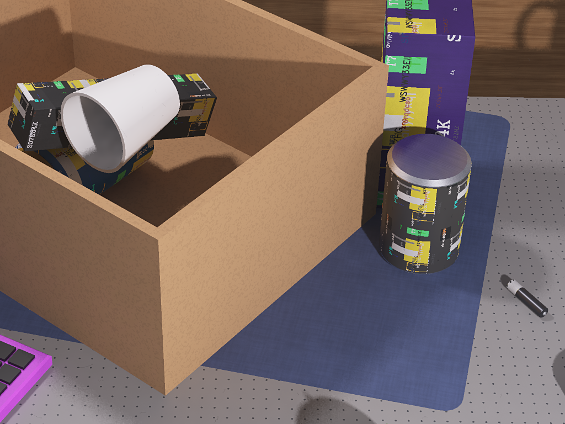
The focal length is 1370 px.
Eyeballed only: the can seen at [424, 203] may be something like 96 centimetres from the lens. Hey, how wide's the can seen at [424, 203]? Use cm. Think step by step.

Distance from the camera ≈ 121.1 cm
Opposite edges: (382, 199), (464, 208)
Size in the image = √((464 − 382)² + (208 − 199)²) = 82 px
True size = distance from the camera × size in the image / focal length = 121.1 × 82 / 1370 = 7.2 cm
